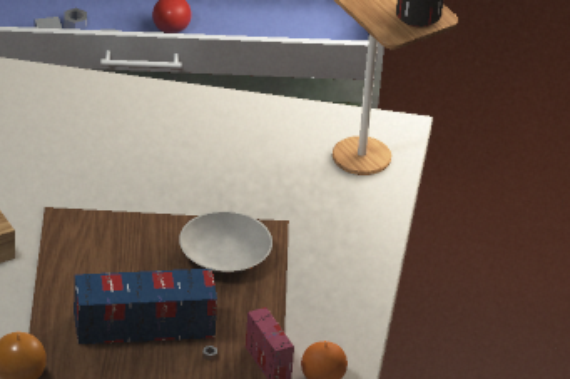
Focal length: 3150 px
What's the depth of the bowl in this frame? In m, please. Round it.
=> Approx. 4.7 meters.
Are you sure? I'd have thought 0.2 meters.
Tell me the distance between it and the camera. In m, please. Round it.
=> Approx. 4.7 meters.
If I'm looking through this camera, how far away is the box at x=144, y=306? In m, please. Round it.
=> Approx. 4.5 meters.
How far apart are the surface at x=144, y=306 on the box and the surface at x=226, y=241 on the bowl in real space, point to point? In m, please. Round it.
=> Approx. 0.3 meters.
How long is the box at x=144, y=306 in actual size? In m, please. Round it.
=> Approx. 0.2 meters.
